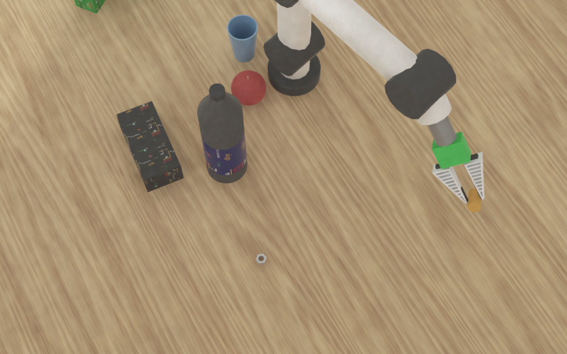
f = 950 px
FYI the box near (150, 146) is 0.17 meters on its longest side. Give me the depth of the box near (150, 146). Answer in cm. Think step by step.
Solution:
Physical span = 17.0 cm, as given
Edge pixels: (134, 107), (166, 184)
Apparent span = sqrt((166 - 134)**2 + (184 - 107)**2) = 83 px
Depth = focal length * physical span / apparent span = 950 * 17.0 / 83 = 194.6 cm
